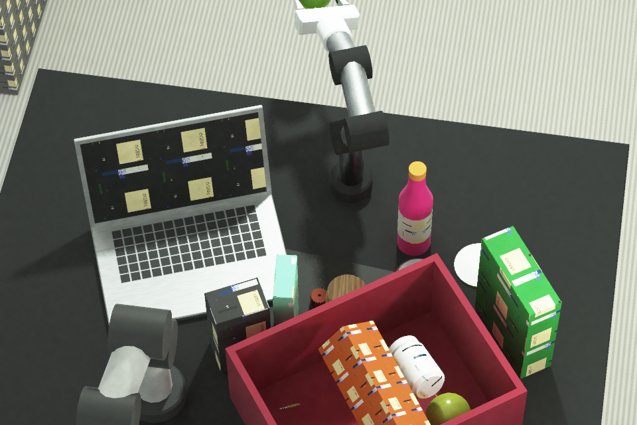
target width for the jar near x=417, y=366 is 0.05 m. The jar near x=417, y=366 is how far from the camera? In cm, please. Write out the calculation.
Real size ≈ 5.5 cm
Edge pixels: (403, 374), (432, 357)
Apparent size = √((432 - 403)² + (374 - 357)²) = 34 px
Focal length ≈ 2010 px
Depth = focal length · real size / apparent size = 2010 · 5.5 / 34 = 325.1 cm
